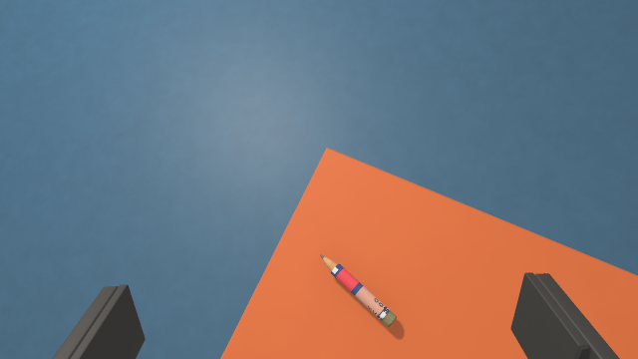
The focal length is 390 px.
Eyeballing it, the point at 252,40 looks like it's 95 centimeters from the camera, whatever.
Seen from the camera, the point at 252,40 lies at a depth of 157.1 centimeters.
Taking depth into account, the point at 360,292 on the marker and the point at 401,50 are 128 centimeters apart.
